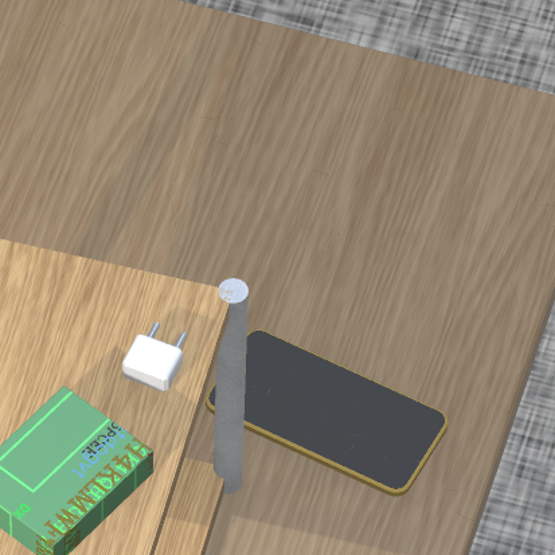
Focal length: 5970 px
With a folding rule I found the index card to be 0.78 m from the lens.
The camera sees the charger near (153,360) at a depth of 3.83 m.
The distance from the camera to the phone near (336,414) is 4.09 m.
